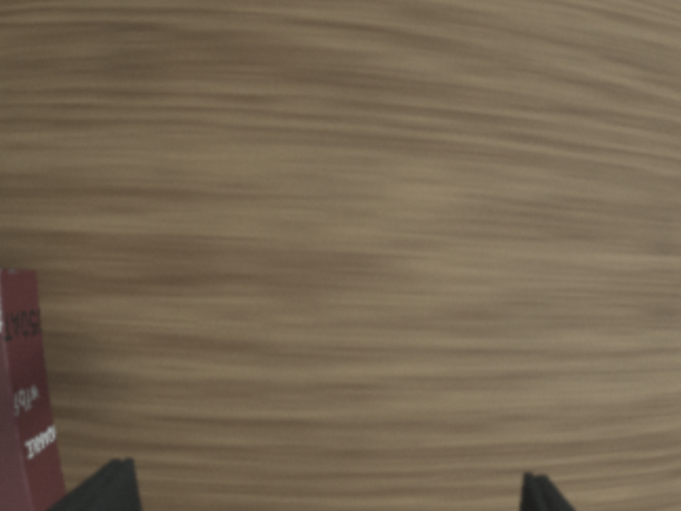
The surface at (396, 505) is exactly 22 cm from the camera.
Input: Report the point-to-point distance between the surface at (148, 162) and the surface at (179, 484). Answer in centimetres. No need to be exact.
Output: 12
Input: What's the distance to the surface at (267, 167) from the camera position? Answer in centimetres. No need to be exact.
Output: 22
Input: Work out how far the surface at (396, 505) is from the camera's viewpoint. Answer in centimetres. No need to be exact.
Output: 22
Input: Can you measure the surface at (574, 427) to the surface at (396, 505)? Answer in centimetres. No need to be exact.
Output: 8
